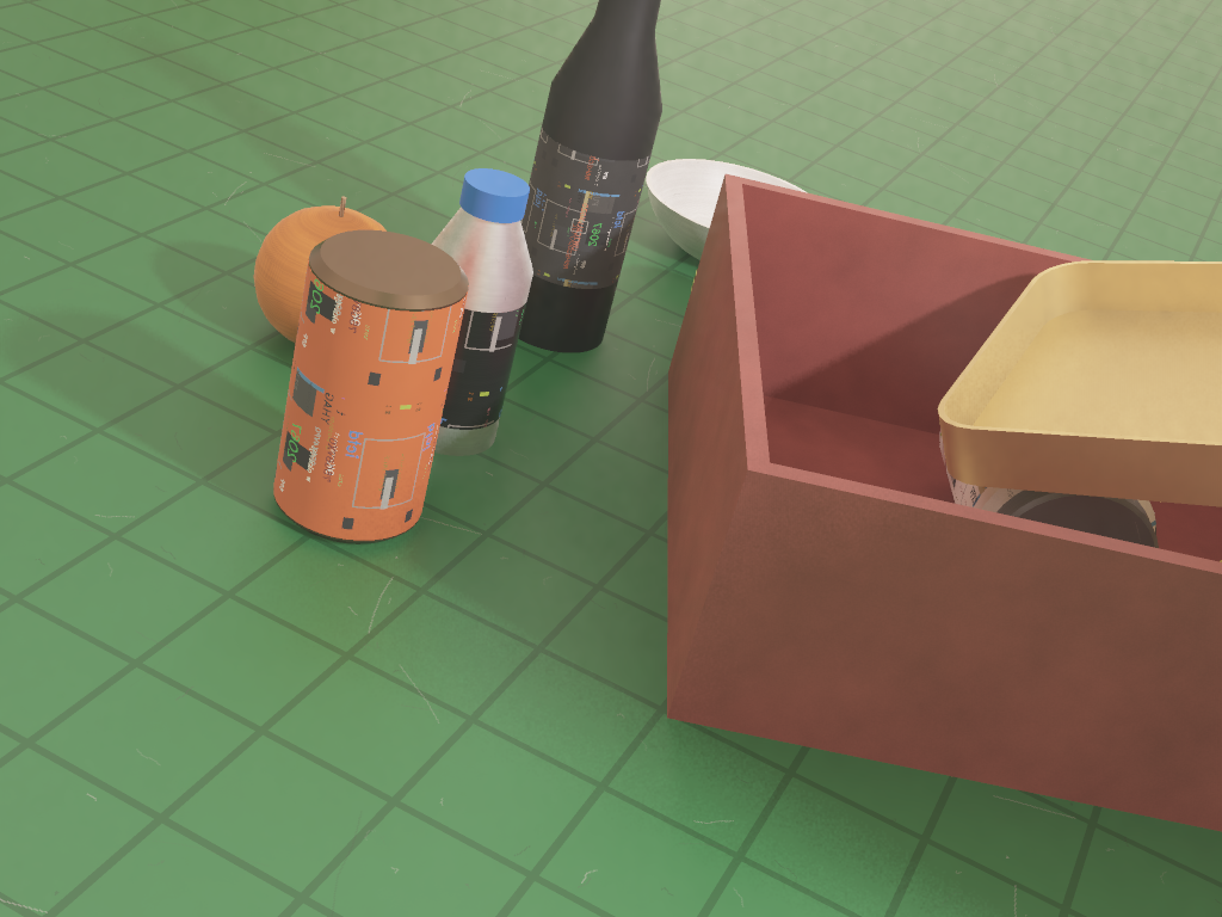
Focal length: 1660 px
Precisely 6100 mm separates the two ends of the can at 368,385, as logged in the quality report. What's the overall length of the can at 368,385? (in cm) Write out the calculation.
6100 mm can't be right, so I'll go by the picture.
Distance ≈ 70.3 cm
Edges: (334, 541), (396, 233)
Apparent span = √((396 − 334)² + (541 − 233)²) = 314 px
Actual span = distance × apparent span / focal length = 70.3 × 314 / 1660 = 13.3 cm
